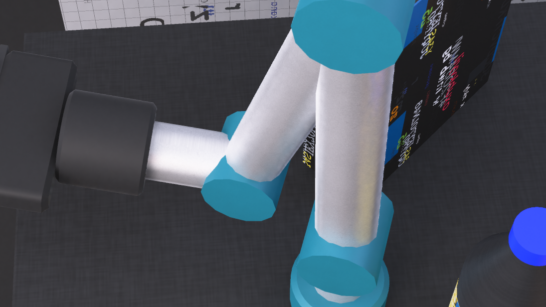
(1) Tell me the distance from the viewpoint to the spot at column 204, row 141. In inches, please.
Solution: 29.9 inches or so.
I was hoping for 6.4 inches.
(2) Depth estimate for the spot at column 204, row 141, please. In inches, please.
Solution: Around 29.9 inches.
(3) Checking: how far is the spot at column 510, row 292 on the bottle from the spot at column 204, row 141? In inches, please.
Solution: About 9.3 inches, straight-line.
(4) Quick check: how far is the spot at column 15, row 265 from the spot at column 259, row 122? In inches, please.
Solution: I'd say 10.4 inches.
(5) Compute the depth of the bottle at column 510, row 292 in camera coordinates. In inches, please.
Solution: Approximately 25.1 inches.
